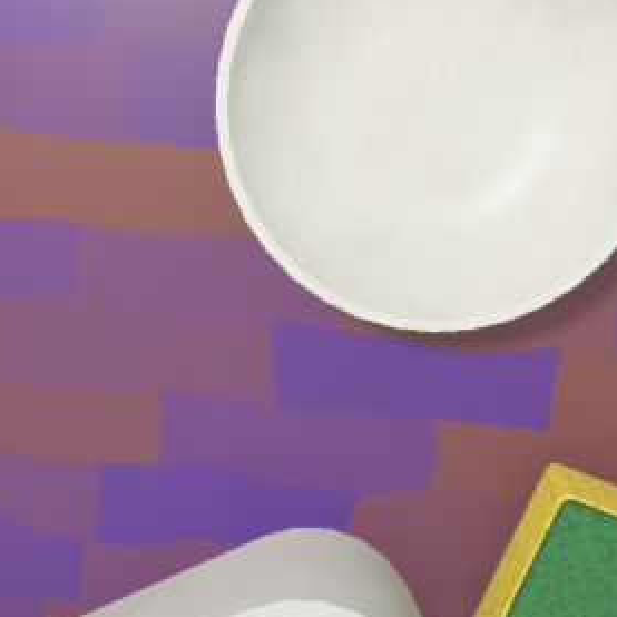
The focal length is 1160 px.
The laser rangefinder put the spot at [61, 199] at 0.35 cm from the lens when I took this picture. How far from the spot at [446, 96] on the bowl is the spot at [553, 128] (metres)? Roughly 0.032 m.
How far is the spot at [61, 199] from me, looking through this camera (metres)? 0.35 cm can't be right. It looks like about 0.355 m.
